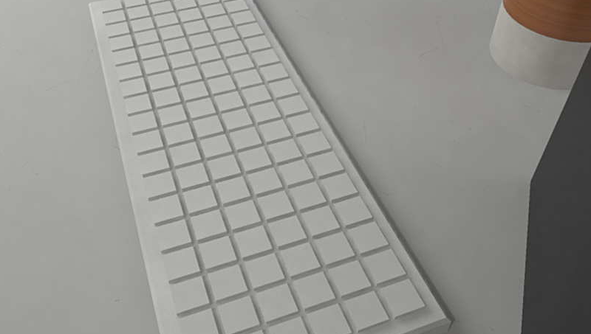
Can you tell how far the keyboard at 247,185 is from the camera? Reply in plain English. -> Its depth is about 31.8 cm.
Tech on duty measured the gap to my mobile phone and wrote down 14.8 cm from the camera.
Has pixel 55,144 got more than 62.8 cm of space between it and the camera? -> No
